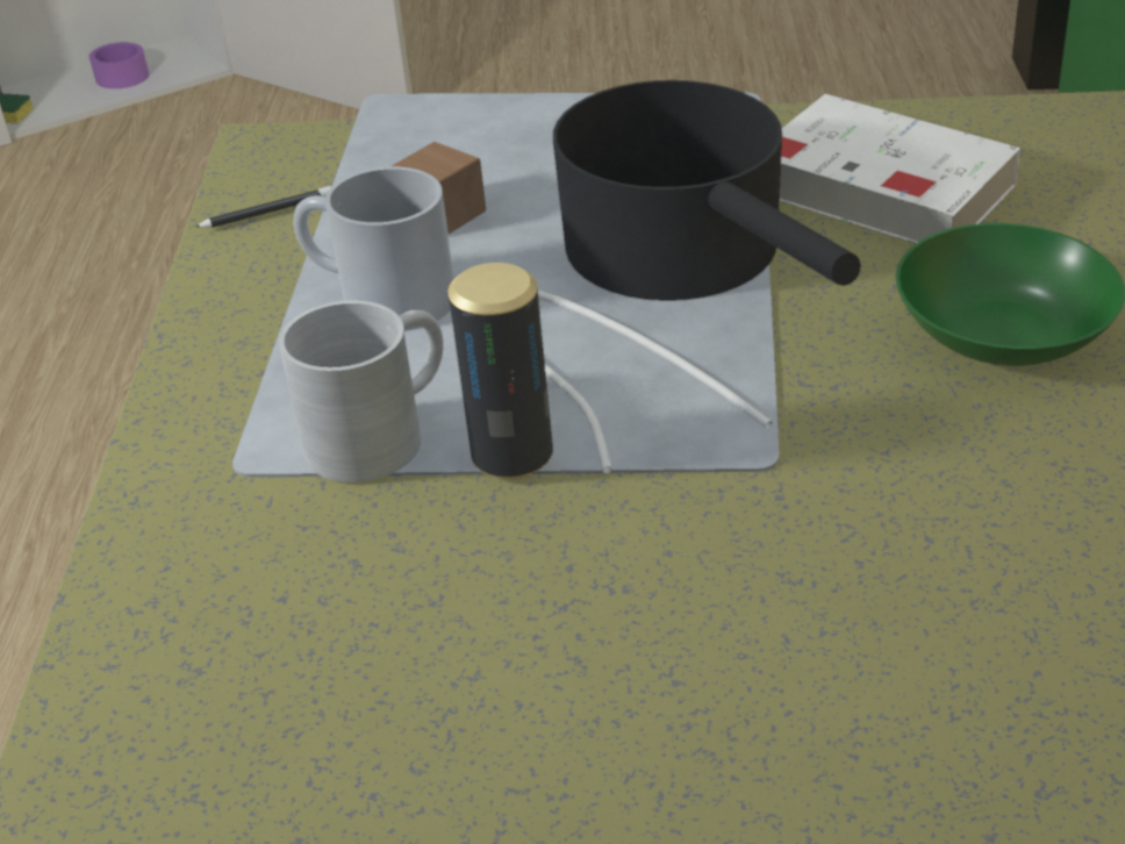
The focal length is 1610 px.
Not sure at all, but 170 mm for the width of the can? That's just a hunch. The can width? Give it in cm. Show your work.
Depth ≈ 98.1 cm
Edges: (460, 375), (544, 366)
Size in the image = √((544 − 460)² + (375 − 366)²) = 84 px
True size = depth × size in the image / focal length = 98.1 × 84 / 1610 = 5.1 cm
